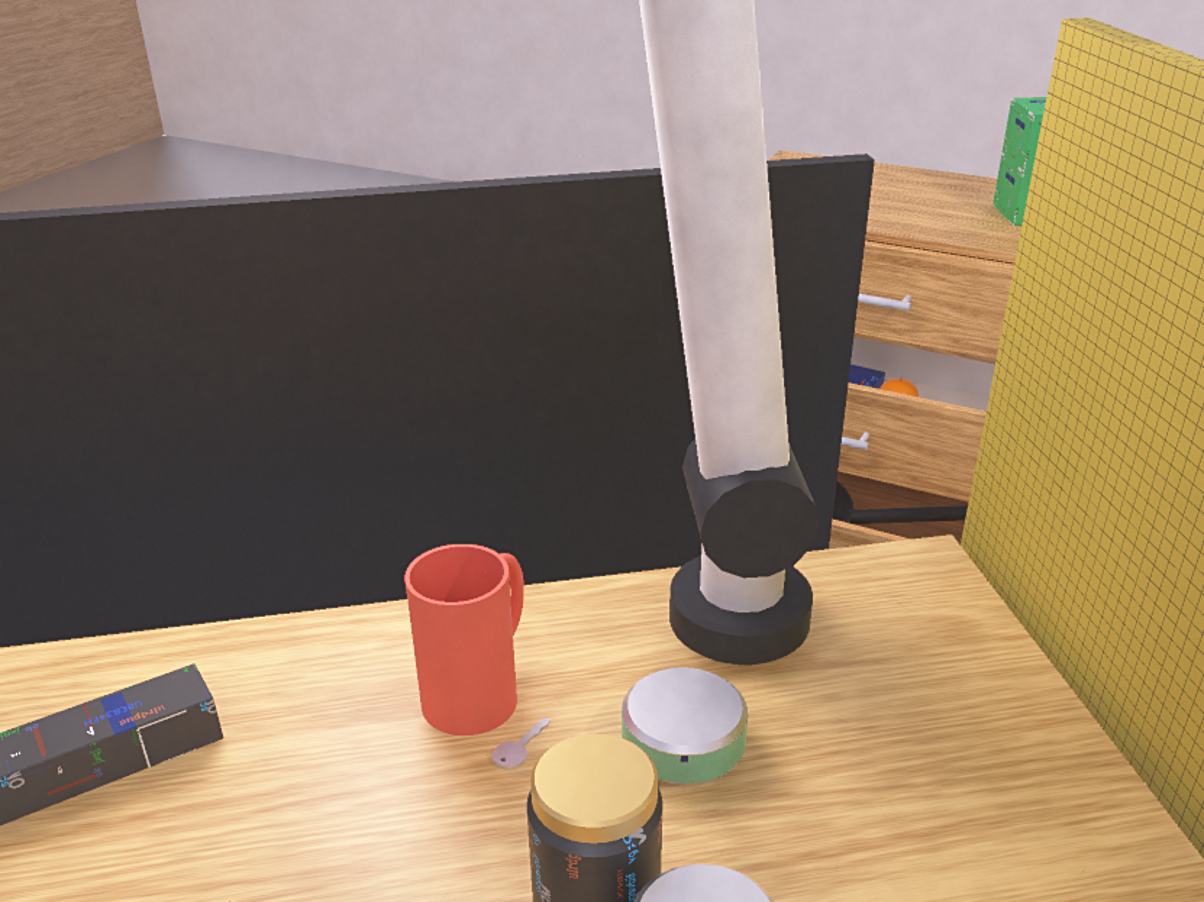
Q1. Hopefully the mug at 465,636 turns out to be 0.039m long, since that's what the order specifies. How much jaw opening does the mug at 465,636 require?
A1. approximately 0.068m

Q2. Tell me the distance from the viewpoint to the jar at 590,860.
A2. approximately 0.575m

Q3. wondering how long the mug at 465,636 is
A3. approximately 0.131m

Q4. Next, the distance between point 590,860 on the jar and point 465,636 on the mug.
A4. approximately 0.233m

